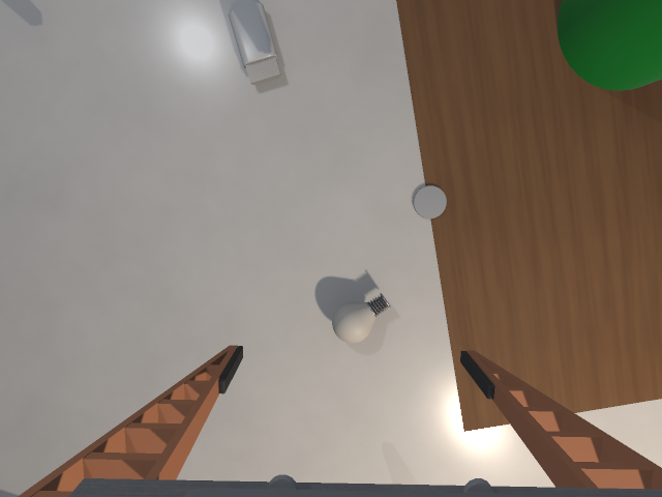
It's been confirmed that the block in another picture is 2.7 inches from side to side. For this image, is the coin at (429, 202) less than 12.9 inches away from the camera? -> yes
